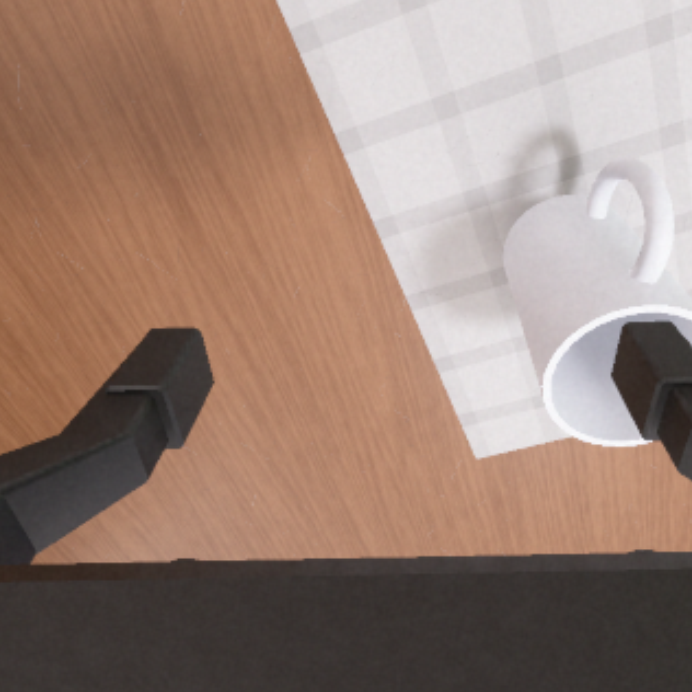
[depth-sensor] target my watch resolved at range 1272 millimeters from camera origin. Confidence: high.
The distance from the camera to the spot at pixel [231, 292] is 314 millimeters.
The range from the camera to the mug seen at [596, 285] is 181 millimeters.
